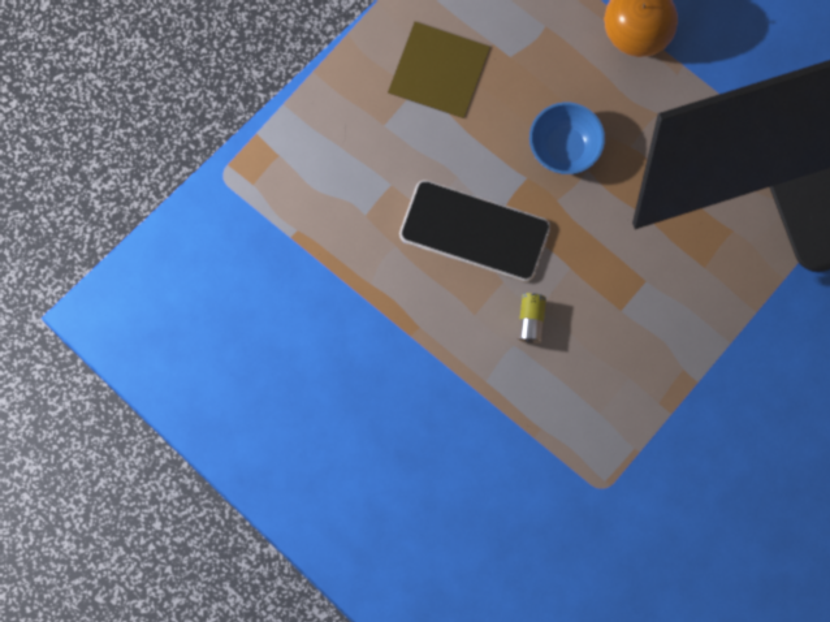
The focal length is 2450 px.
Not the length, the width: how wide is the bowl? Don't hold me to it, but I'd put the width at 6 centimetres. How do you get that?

Depth ~ 267.9 cm
Edges: (530, 137), (604, 137)
Span in the image = 604 - 530 = 74 px
True span = depth * span in the image / focal length = 267.9 * 74 / 2450 = 8.1 cm
